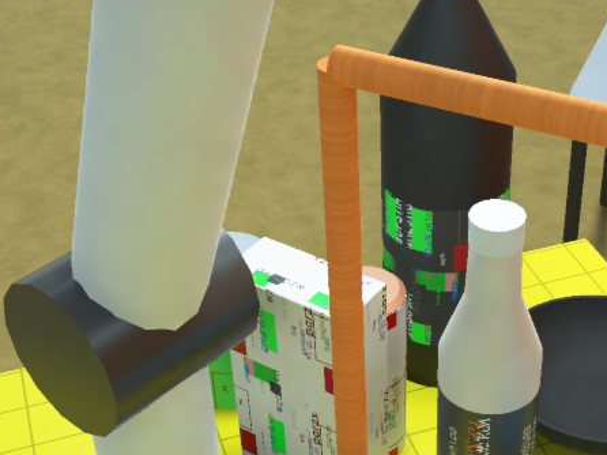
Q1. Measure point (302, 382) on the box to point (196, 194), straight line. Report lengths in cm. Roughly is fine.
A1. 22

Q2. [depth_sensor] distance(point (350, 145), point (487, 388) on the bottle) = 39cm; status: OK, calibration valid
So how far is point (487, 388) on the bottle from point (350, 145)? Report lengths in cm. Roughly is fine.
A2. 39

